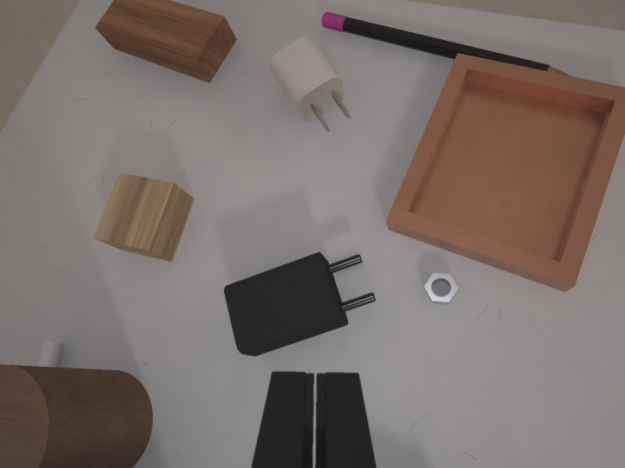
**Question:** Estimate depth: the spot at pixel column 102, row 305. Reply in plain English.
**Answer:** About 0.251 m from the camera.

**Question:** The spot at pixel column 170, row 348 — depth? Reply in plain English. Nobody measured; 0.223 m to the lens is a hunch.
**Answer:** Maybe 0.234 m.

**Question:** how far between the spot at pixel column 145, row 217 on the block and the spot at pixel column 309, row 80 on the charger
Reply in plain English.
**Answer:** Roughly 0.109 m.

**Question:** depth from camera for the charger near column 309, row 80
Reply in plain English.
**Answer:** Close to 0.233 m.

